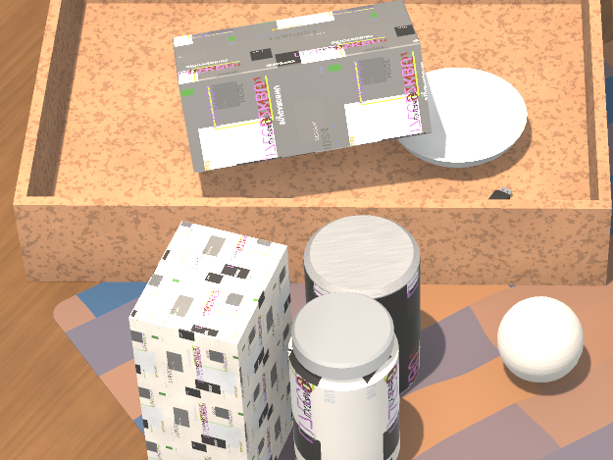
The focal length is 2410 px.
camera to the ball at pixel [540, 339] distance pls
Close to 1.55 metres.

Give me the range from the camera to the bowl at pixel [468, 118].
The bowl at pixel [468, 118] sits about 1.76 metres away.

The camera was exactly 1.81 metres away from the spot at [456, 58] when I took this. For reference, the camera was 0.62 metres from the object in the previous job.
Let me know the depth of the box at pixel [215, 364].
The depth is 1.43 metres.

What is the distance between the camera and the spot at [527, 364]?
Depth: 1.56 metres.

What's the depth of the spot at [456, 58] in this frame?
1.81 metres.

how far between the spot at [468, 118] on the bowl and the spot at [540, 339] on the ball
Straight line: 0.26 metres.

